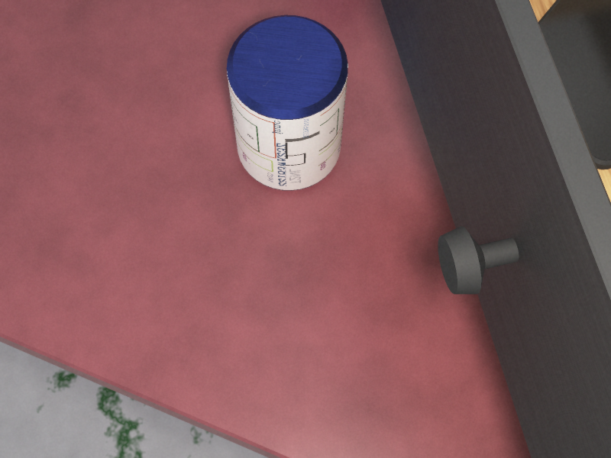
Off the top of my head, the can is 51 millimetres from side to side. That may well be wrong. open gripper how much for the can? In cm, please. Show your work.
Distance from the camera: about 55.3 cm
Opposite edges: (231, 103), (344, 103)
Span in the image = 344 - 231 = 113 px
Focal length: about 900 px
Real span = distance from the camera * span in the image / focal length = 55.3 * 113 / 900 = 6.9 cm
